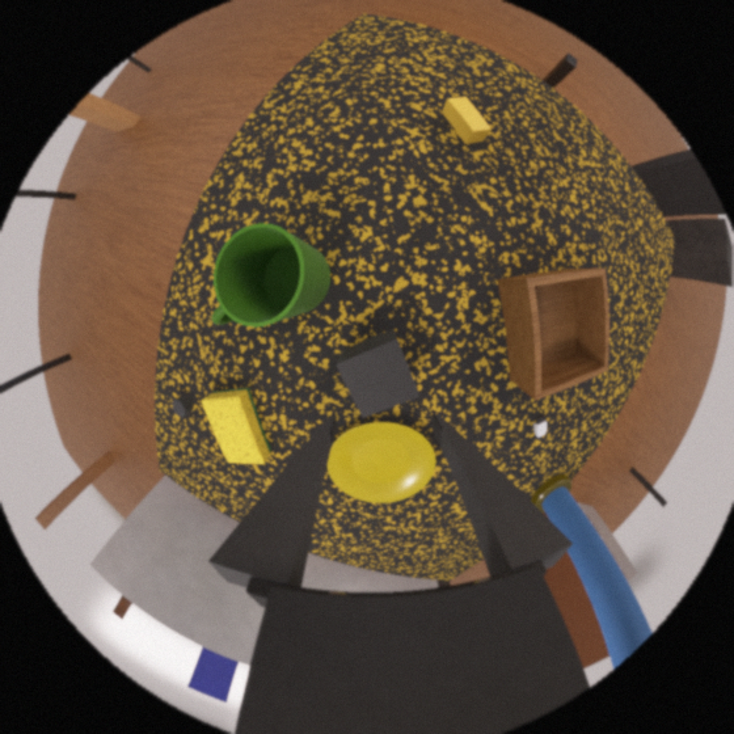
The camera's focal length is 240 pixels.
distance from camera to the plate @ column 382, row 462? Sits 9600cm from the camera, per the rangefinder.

About 31cm, going by the photo. Is 9600cm a typo?

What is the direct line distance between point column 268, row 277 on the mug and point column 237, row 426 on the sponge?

It comes to 19cm.

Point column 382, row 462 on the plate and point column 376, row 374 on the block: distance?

I'd say 15cm.

